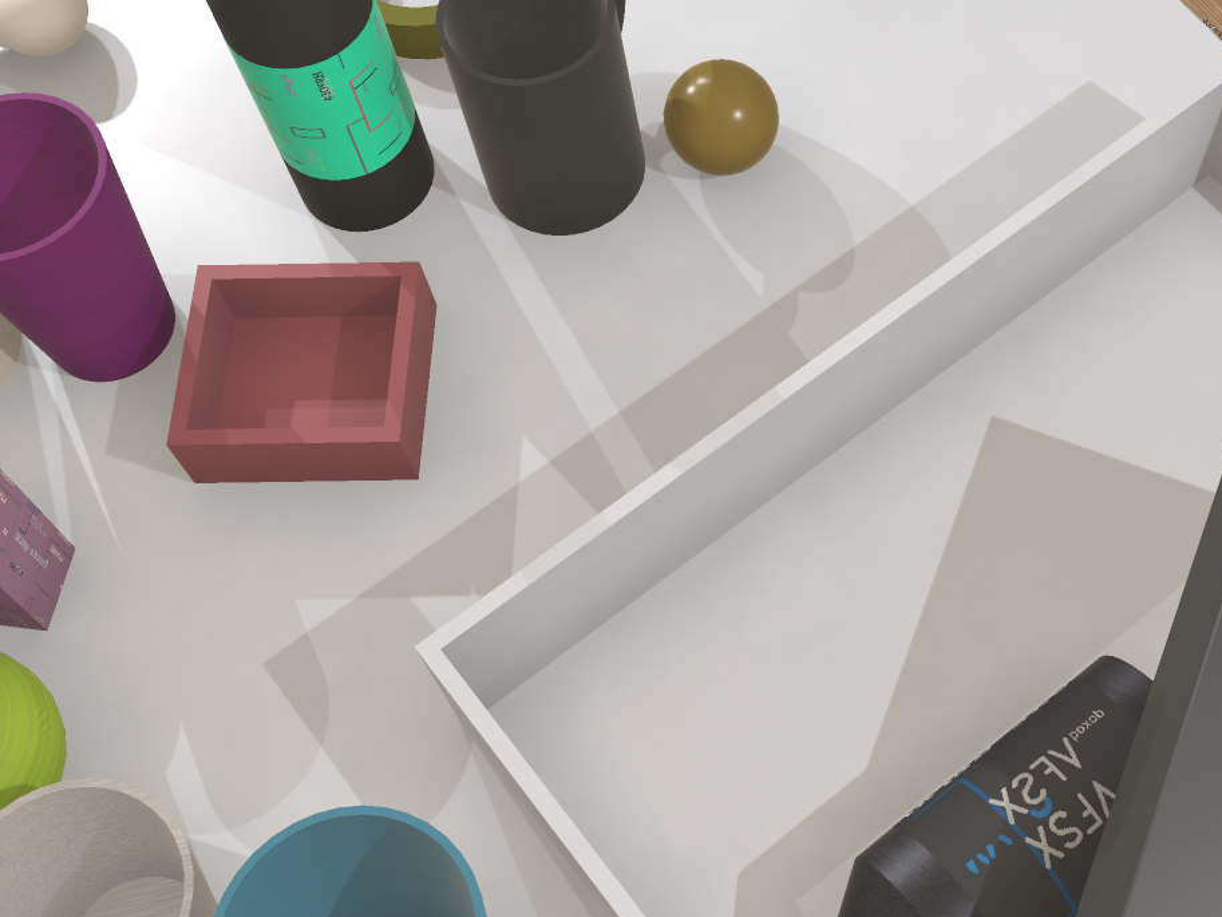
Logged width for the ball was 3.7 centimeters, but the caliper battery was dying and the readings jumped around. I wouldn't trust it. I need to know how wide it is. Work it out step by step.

Distance from the camera ~ 82.1 cm
Edges: (664, 117), (778, 117)
Span in pixels = 778 - 664 = 114 px
Focal length ~ 1930 px
Real span = distance from the camera * span in pixels / focal length = 82.1 * 114 / 1930 = 4.8 cm
